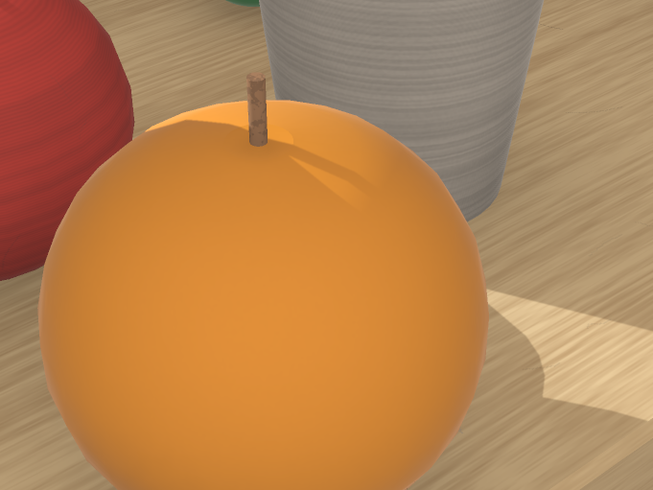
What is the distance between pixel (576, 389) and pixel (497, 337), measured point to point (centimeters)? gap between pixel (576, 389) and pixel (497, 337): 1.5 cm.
1.5 cm

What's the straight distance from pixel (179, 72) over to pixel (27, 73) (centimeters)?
8 cm

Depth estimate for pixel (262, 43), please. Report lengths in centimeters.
26.2 cm

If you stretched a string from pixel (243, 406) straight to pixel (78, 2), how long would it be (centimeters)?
8.5 cm

